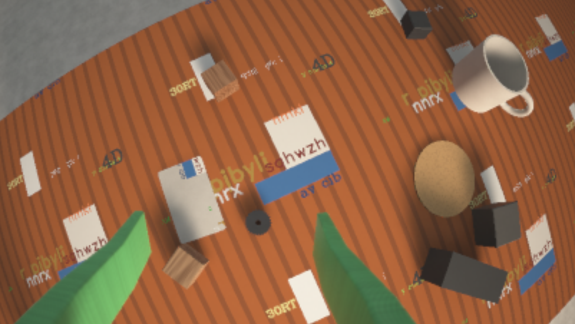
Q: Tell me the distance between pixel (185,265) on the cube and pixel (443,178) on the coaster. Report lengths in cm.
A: 31 cm
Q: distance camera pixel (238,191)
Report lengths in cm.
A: 33.3 cm
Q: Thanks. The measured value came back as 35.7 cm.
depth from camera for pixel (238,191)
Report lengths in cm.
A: 35.7 cm
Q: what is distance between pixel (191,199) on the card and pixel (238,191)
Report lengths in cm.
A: 5.7 cm
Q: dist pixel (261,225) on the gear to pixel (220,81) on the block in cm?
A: 17.2 cm
